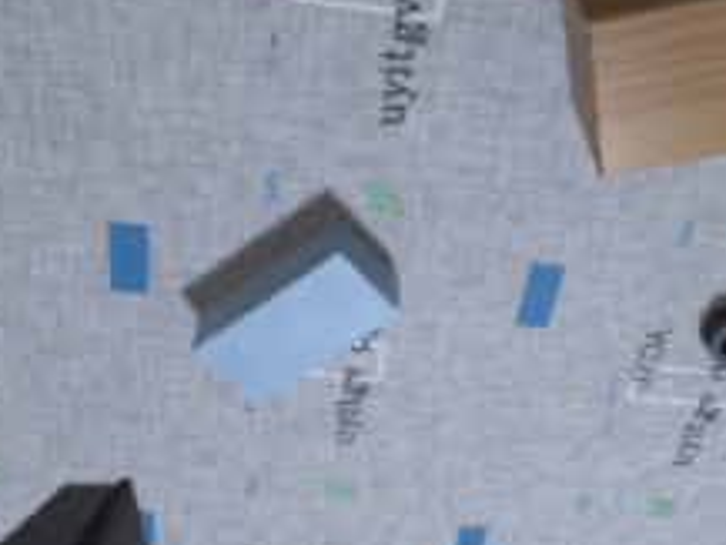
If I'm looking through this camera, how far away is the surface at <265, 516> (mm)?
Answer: 531 mm
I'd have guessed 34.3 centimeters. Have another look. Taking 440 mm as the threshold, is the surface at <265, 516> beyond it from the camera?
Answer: yes
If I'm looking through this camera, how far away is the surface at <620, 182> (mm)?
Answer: 410 mm
